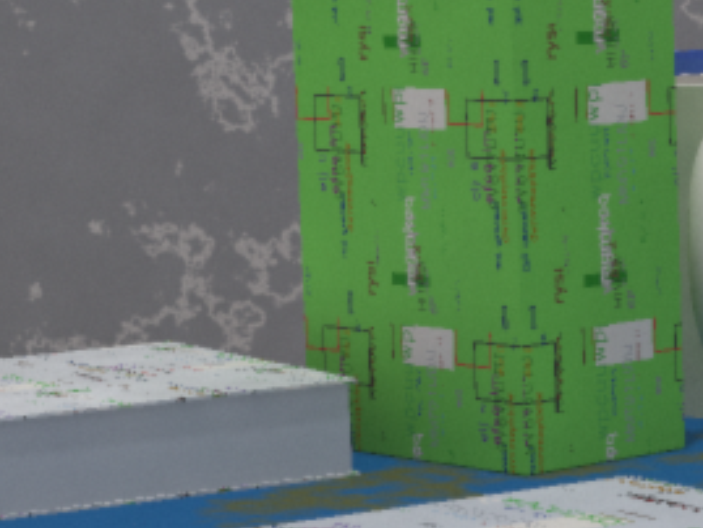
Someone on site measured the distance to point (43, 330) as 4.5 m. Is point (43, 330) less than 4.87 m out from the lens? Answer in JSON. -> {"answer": true}
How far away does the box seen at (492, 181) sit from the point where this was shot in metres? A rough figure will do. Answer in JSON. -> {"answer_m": 0.95}
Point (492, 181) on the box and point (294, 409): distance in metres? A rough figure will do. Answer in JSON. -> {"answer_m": 0.08}
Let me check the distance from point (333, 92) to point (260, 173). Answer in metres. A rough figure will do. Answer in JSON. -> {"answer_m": 3.41}
